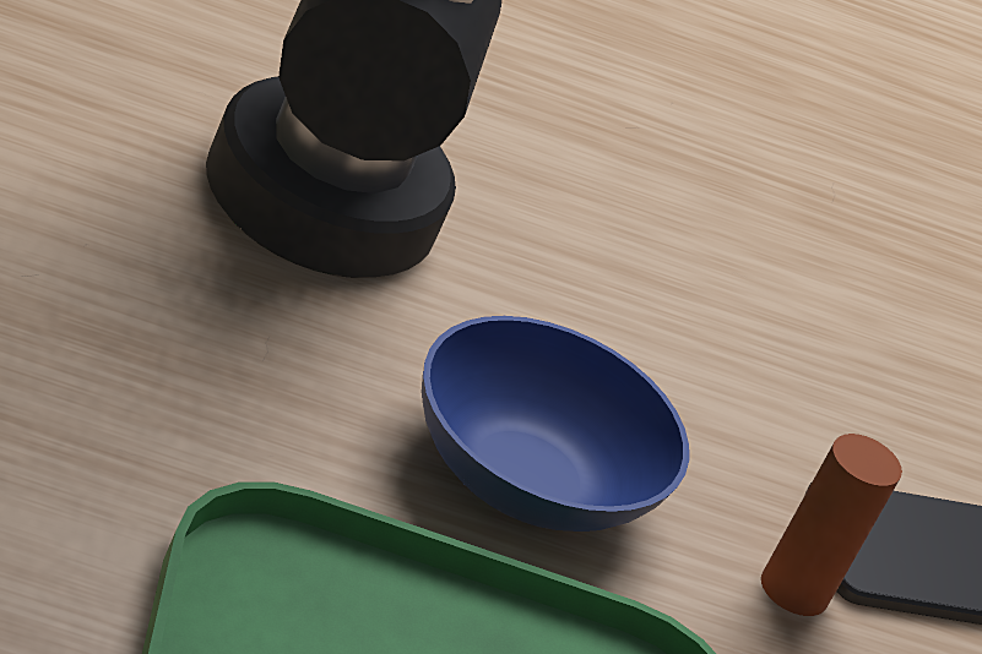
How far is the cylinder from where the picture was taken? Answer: 1.67 meters
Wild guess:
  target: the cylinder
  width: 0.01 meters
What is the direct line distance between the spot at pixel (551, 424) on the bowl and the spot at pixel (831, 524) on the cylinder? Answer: 0.14 meters
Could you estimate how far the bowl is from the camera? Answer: 1.74 meters
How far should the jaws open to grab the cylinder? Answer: 0.03 meters
